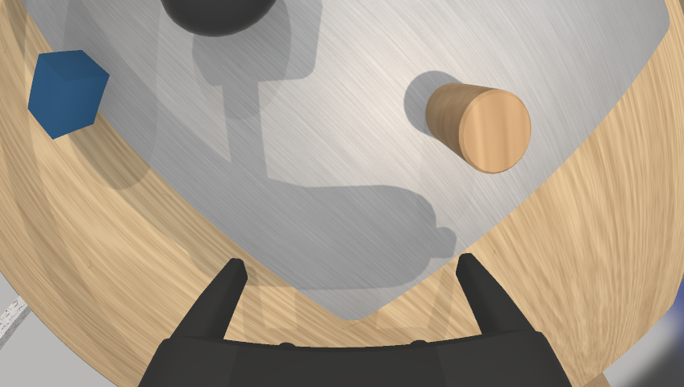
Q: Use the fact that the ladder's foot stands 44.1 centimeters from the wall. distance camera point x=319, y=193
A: 12.3 centimeters
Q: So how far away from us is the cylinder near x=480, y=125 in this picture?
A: 7.2 centimeters
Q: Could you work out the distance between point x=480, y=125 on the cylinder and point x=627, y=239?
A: 21.6 centimeters
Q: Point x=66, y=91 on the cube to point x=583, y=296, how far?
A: 36.6 centimeters
